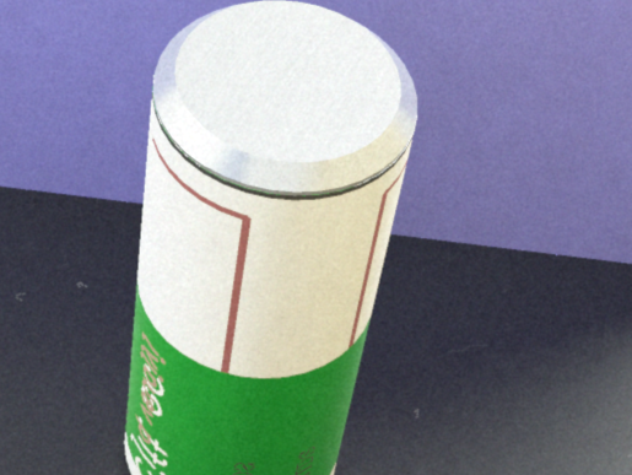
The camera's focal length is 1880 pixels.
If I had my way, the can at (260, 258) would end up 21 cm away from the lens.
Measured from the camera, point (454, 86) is 48 cm away.
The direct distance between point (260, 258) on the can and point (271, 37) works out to 4 cm.
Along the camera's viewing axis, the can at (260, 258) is 37 cm out.
